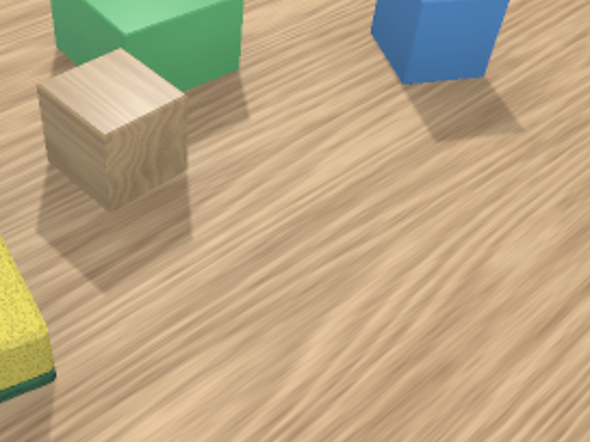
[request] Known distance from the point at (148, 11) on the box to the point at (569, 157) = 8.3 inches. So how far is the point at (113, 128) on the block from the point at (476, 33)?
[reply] 7.8 inches
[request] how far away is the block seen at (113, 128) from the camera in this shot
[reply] 12.4 inches
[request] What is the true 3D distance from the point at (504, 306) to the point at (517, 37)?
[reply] 8.1 inches
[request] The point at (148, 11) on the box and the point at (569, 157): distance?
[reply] 8.3 inches
